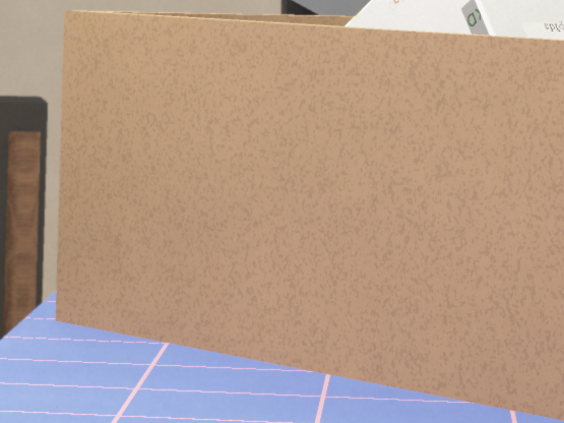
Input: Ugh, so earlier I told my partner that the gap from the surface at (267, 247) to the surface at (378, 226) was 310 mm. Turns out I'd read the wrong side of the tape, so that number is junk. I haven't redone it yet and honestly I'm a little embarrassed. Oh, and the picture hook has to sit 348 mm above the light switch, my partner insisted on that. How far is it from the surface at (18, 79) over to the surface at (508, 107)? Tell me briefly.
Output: Estimated: 3134 mm.
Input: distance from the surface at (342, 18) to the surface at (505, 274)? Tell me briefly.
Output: About 178 mm.
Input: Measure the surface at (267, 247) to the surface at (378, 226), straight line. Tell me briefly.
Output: roughly 38 mm
